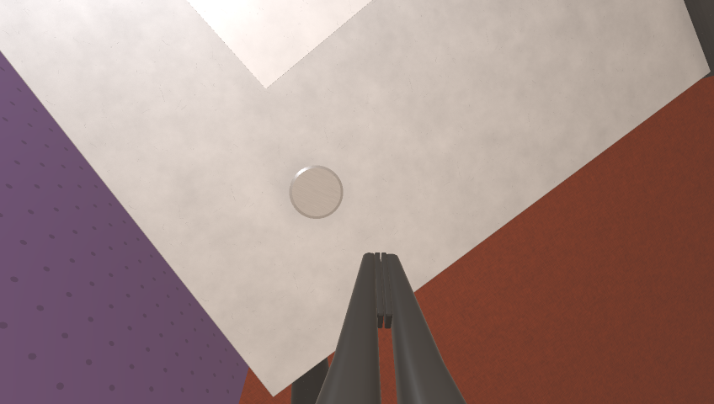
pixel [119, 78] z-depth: 43 cm.
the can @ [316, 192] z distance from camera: 39 cm.
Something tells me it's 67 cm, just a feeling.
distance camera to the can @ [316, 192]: 39 cm.
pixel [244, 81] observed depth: 46 cm.
